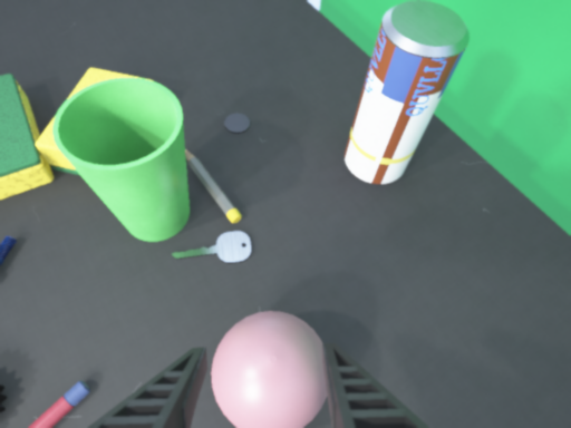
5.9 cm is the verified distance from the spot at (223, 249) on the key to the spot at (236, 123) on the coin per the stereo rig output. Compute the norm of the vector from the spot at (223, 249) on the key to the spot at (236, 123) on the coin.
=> 5.9 cm.
